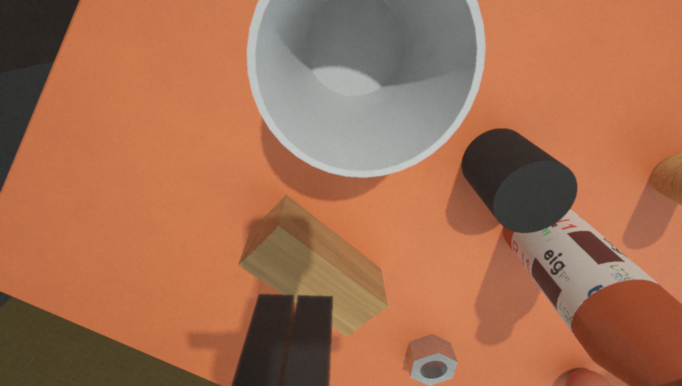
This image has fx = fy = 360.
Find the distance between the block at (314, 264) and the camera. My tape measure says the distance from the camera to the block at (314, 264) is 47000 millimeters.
It looks closer to 233 millimeters, so I'd double-check that 47000 millimeters.
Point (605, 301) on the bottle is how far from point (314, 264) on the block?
Approximately 159 millimeters
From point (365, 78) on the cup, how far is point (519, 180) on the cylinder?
Approximately 104 millimeters
